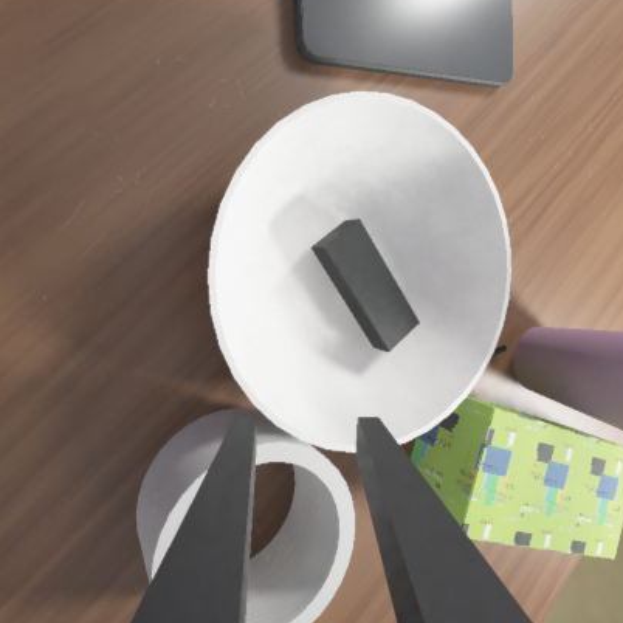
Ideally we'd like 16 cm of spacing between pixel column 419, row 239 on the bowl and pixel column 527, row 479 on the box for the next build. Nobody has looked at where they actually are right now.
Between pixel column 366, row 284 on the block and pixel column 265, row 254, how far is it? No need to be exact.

~6 cm

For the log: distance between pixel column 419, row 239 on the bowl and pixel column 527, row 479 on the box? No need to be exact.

~15 cm

